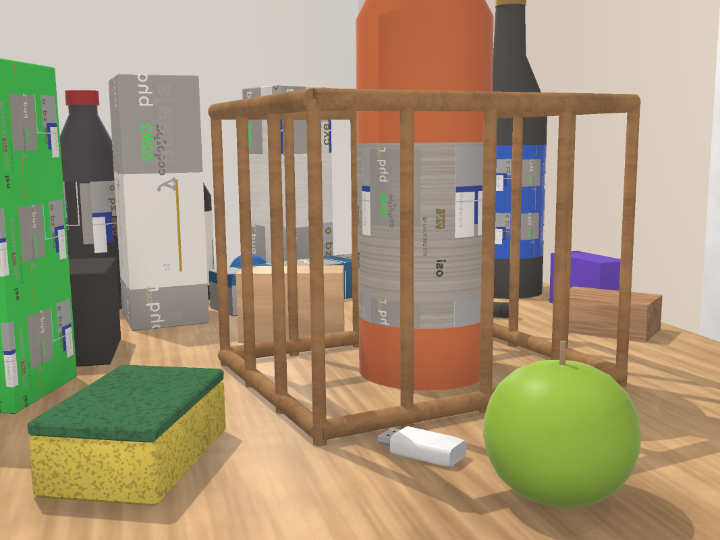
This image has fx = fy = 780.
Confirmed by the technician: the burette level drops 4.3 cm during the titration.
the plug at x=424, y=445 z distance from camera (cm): 38.5
